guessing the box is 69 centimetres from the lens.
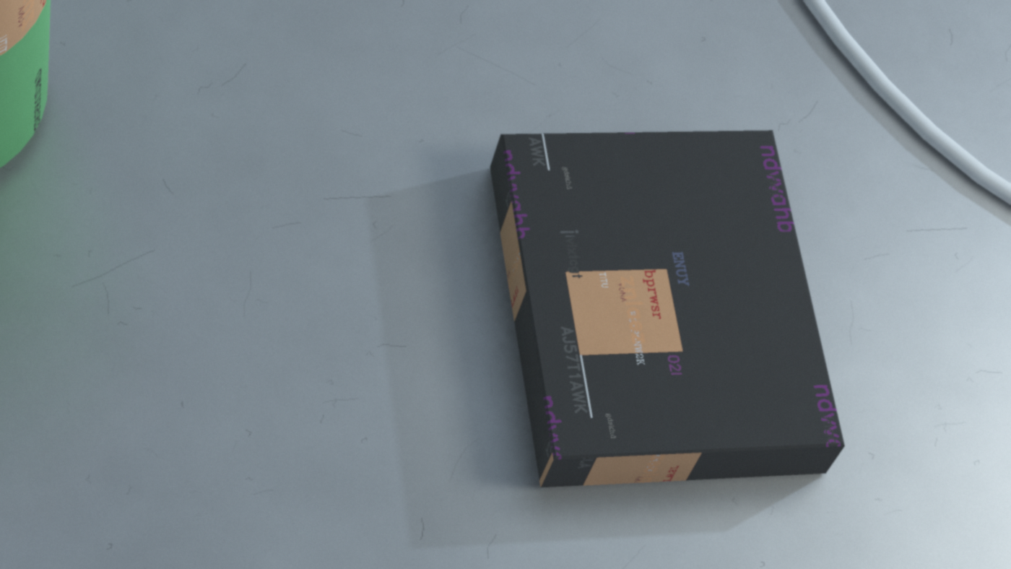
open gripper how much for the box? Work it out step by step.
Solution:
Distance ~ 76.7 cm
Edge pixels: (515, 327), (806, 281)
Apparent size = sqrt((806 - 515)**2 + (327 - 281)**2) = 295 px
Focal length ~ 2360 px
Actual size = distance * apparent size / focal length = 76.7 * 295 / 2360 = 9.6 cm
